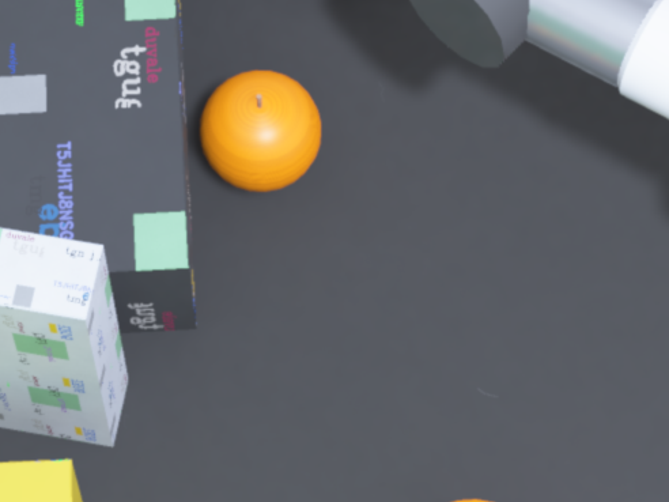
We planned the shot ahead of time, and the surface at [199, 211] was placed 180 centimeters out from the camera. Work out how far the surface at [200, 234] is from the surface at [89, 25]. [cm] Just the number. 16.3
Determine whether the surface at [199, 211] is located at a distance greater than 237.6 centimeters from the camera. no
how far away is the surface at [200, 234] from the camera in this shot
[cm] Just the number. 179.3
